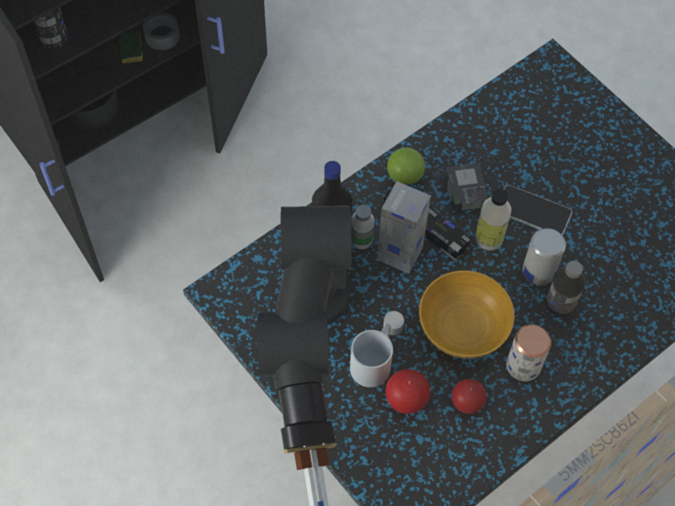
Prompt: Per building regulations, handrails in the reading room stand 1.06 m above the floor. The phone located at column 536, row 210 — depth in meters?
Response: 2.45 m

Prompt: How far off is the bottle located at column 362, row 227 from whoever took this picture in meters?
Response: 2.34 m

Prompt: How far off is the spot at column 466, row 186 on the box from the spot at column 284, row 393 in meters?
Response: 0.73 m

